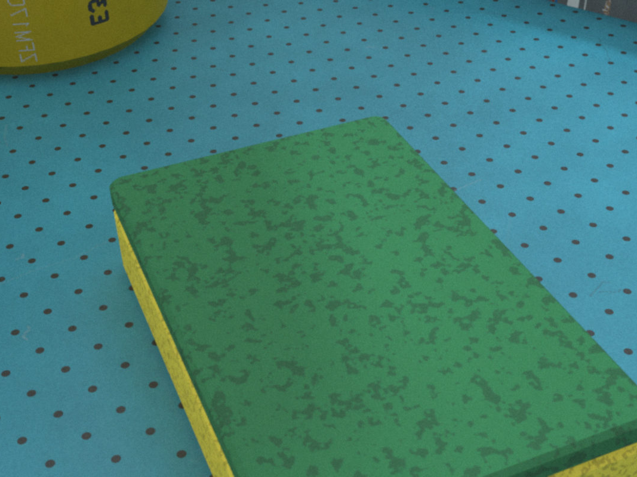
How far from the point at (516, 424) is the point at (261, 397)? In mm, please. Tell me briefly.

Roughly 42 mm in a straight line.

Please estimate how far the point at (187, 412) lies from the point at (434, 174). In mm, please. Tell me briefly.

Roughly 75 mm in a straight line.

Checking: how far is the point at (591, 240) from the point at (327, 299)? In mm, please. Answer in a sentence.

I get 84 mm.

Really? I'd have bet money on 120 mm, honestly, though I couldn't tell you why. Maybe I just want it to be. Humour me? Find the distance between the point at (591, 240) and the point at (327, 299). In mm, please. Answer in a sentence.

That's roughly 84 mm.

